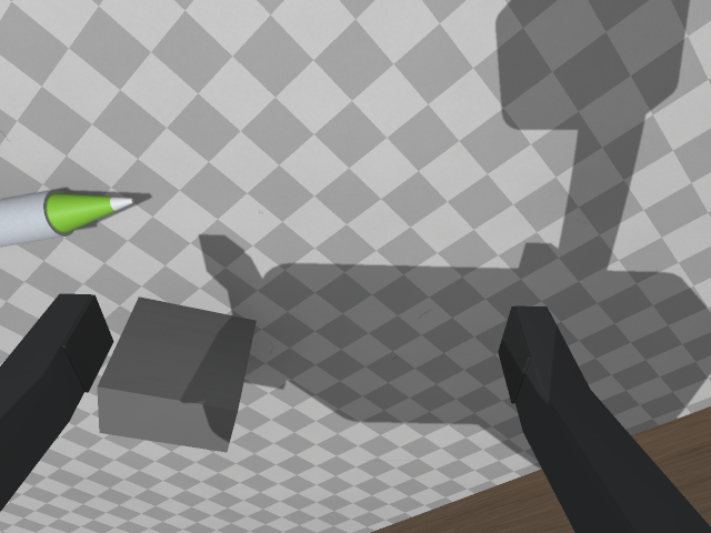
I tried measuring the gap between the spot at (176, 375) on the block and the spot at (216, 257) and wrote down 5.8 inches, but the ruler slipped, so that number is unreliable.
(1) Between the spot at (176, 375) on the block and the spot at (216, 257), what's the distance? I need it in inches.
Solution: 1.4 inches
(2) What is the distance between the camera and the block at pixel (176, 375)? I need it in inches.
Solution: 5.9 inches
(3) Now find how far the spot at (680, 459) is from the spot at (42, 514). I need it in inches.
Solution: 74.2 inches
